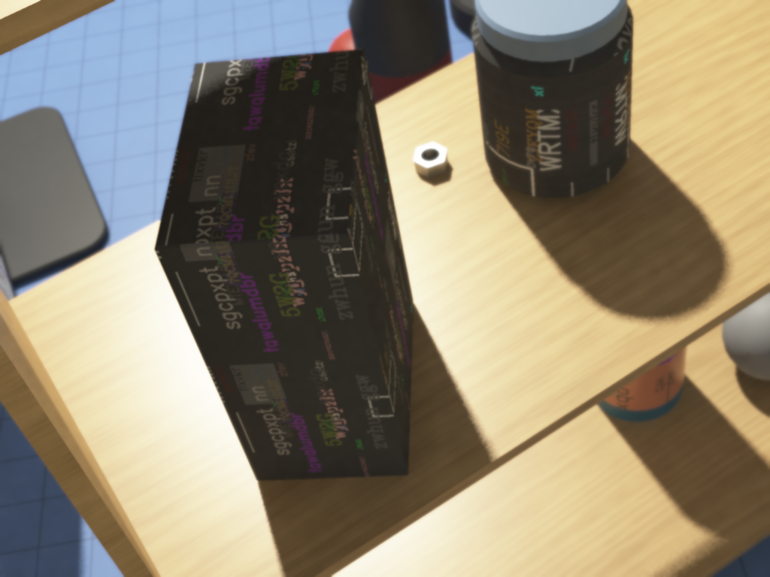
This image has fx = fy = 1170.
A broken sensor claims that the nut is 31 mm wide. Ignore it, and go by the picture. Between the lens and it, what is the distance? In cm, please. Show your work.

True size ≈ 1.7 cm
Edges: (415, 163), (446, 157)
Size in the image = √((446 - 415)² + (163 - 157)²) = 32 px
Distance from the camera = focal length · true size / size in the image = 1170 · 1.7 / 32 = 62.2 cm
